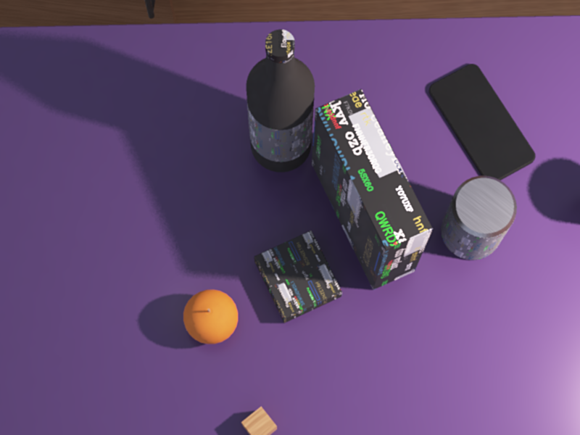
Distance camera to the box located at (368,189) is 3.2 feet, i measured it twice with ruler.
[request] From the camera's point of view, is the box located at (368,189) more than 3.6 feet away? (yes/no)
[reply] No.
